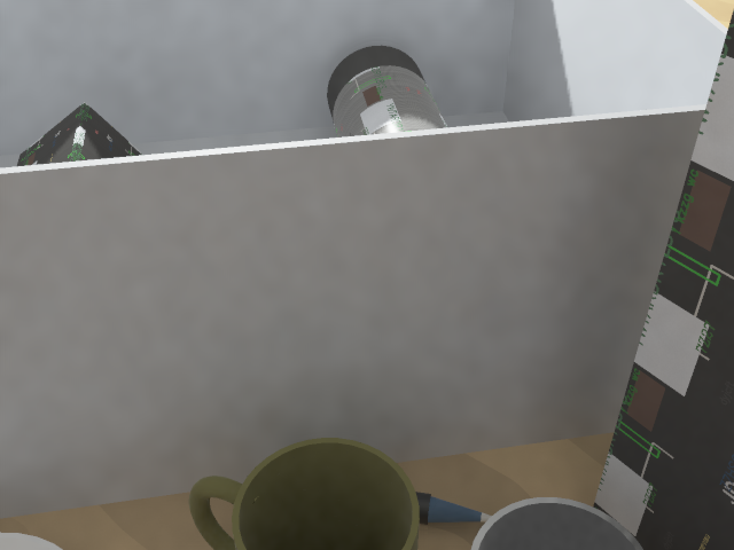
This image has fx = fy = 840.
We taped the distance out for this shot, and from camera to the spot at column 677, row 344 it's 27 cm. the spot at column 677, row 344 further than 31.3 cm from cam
No.

